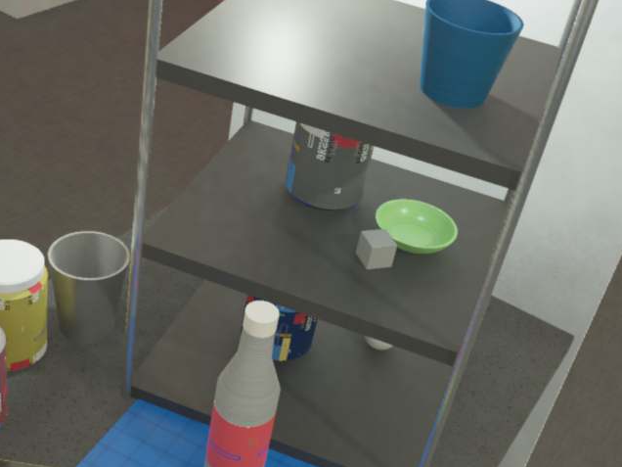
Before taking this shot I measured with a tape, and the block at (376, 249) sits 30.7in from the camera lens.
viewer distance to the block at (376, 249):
30.7in
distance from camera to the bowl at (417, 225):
33.6in
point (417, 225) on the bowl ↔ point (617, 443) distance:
44.1in
